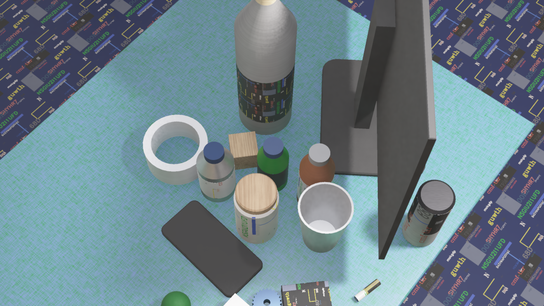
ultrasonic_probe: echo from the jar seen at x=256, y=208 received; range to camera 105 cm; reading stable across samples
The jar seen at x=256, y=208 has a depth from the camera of 105 cm.
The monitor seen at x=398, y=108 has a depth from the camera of 94.3 cm.
